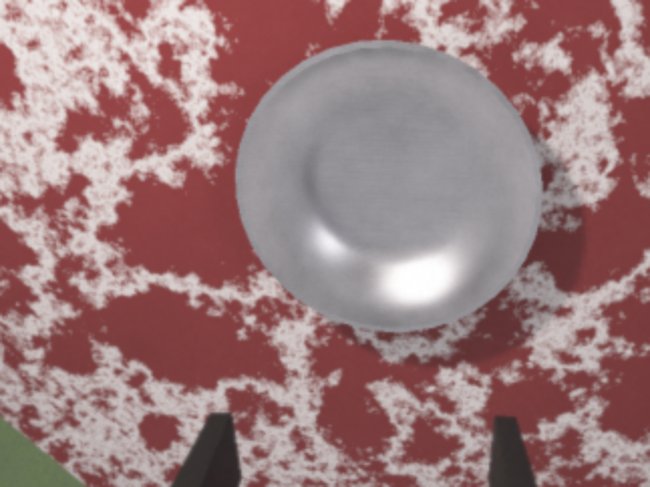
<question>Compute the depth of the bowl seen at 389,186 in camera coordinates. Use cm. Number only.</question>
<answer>33.3</answer>
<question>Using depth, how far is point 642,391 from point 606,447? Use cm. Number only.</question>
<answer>5.3</answer>
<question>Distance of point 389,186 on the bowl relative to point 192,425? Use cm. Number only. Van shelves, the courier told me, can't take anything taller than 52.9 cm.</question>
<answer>23.4</answer>
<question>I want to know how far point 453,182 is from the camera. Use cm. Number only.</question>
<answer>32.5</answer>
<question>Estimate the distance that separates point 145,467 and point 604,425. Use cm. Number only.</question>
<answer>33.7</answer>
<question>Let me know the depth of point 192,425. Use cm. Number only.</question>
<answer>44.4</answer>
